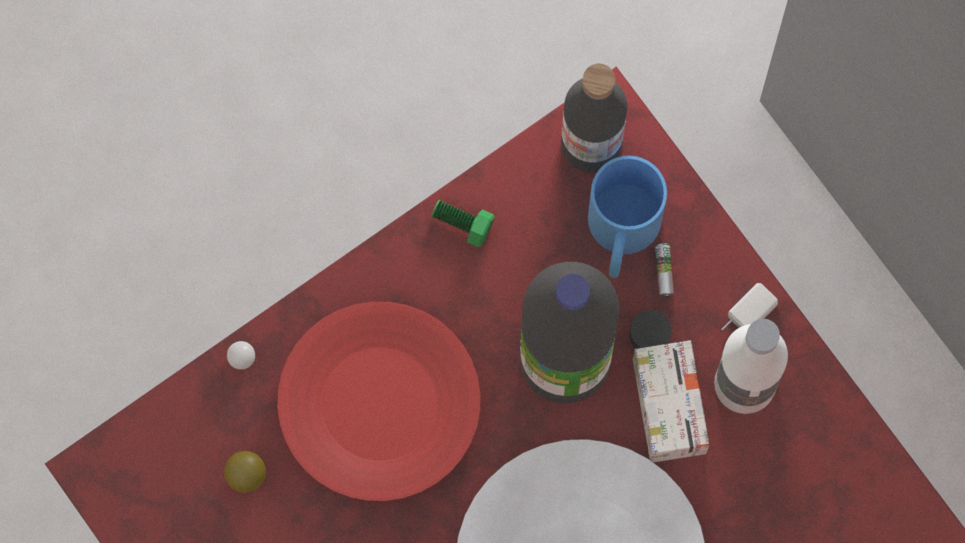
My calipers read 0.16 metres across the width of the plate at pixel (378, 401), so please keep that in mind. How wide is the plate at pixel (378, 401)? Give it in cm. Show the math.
Actual span ≈ 16.0 cm (your figure)
There's nothing to calculate: the width is 16.0 cm.
